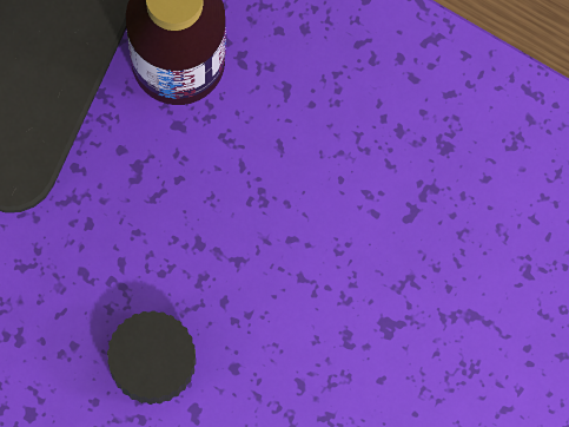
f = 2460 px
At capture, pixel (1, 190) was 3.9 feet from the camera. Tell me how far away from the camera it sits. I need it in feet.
3.9 feet
